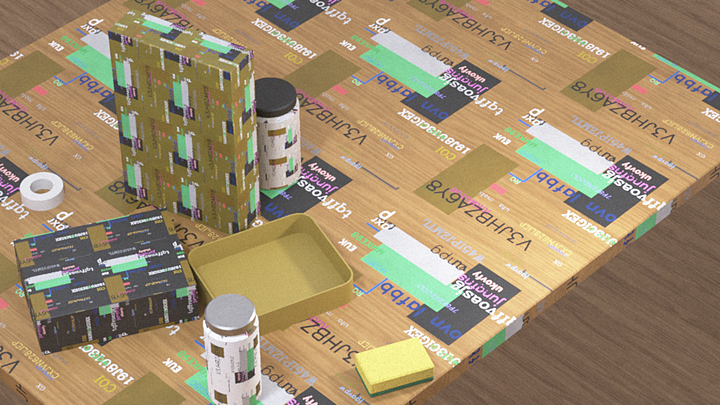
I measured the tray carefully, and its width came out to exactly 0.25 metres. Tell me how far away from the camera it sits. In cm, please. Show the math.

True span = 25.0 cm (given)
Edges: (202, 300), (339, 253)
Span in pixels = √((339 - 202)² + (300 - 253)²) = 145 px
Focal length ≈ 1940 px
Distance = focal length · true span / span in pixels = 1940 · 25.0 / 145 = 334.5 cm
